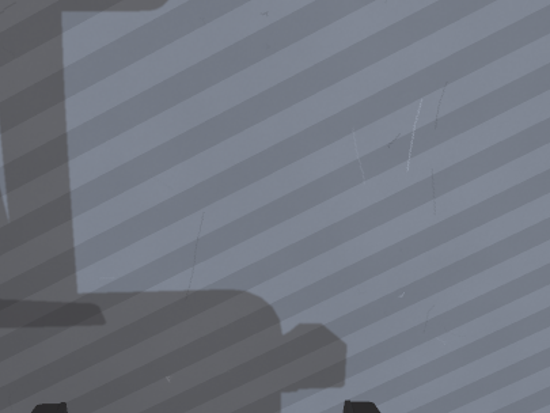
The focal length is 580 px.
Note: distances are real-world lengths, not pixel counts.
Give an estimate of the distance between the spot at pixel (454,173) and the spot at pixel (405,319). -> 4.6 cm.
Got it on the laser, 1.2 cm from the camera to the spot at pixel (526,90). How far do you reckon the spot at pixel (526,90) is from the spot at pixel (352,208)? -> 5.4 cm.
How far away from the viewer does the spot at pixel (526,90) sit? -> That 1.2 cm doesn't fit this picture. I'd estimate 15.6 cm.
